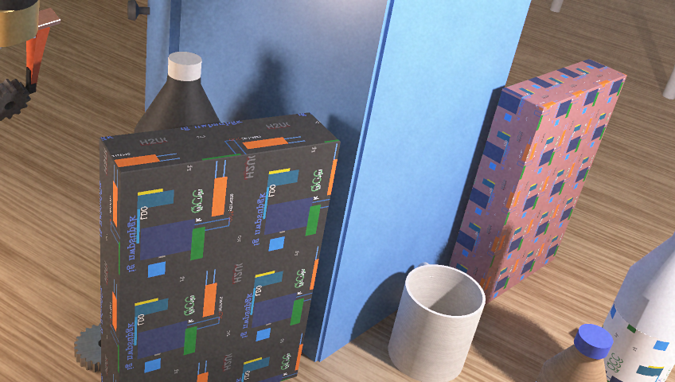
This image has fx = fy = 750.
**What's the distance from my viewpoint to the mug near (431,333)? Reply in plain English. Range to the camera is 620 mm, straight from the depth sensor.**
The camera sees the mug near (431,333) at a depth of 620 mm.

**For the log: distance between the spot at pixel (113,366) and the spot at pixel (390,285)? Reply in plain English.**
The spot at pixel (113,366) and the spot at pixel (390,285) are 259 mm apart.

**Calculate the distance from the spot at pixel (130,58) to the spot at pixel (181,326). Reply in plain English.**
The direct distance between the spot at pixel (130,58) and the spot at pixel (181,326) works out to 671 mm.

